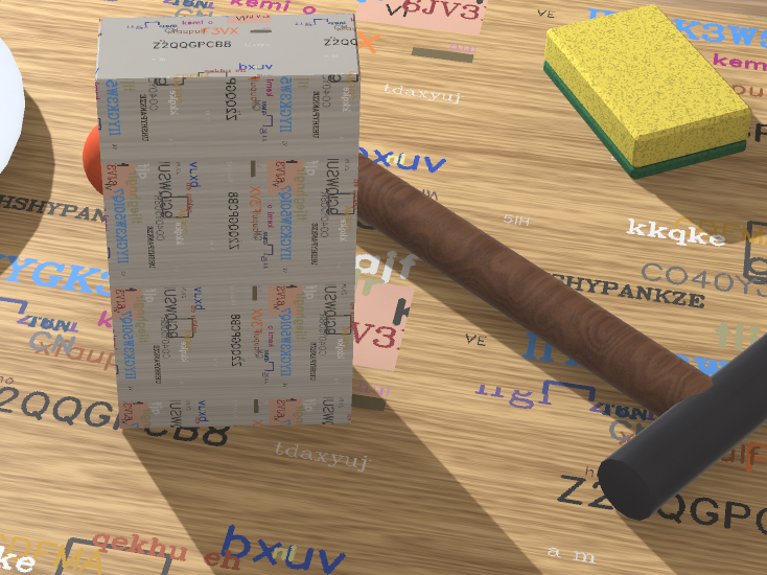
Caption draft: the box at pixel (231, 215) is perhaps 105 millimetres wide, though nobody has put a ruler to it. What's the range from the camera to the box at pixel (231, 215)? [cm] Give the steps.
Actual size ≈ 9.2 cm
Edge pixels: (106, 223), (357, 218)
Apparent size = √((357 - 106)² + (223 - 218)²) = 251 px
Focal length ≈ 2140 px
Distance from the camera = focal length × actual size / apparent size = 2140 × 9.2 / 251 = 78.4 cm
